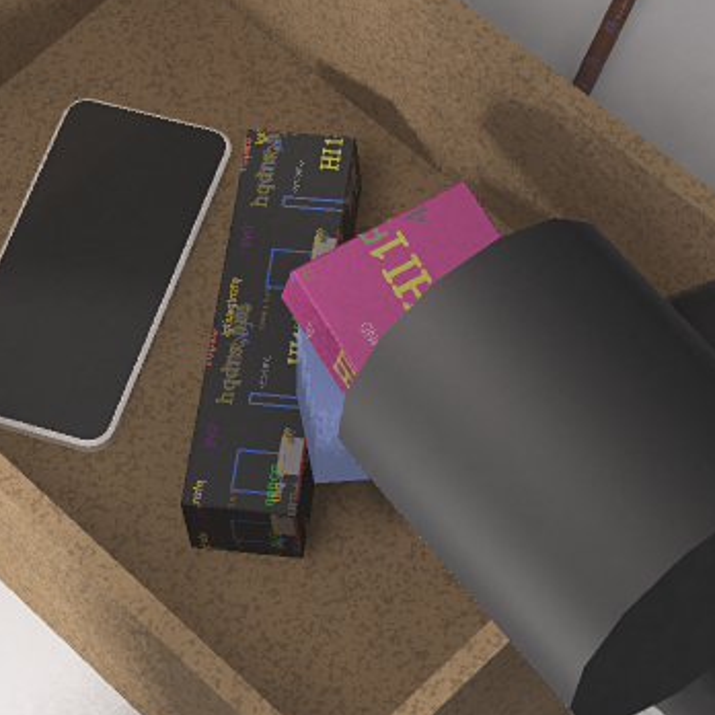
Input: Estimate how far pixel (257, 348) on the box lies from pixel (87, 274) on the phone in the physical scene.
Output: 0.097 m
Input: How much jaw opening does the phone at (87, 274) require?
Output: 0.076 m
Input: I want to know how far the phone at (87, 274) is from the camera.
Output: 1.199 m
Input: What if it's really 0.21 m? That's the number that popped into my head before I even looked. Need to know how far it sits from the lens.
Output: 1.199 m
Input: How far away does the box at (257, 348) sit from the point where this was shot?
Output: 1.137 m
